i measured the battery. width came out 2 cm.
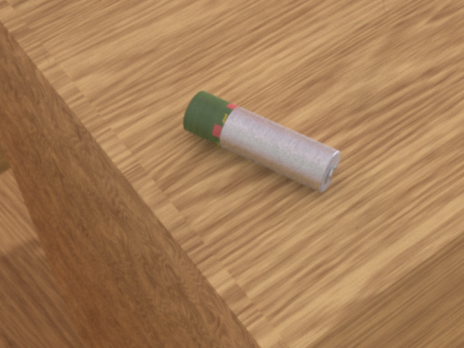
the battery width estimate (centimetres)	2
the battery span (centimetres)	8
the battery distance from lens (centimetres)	48
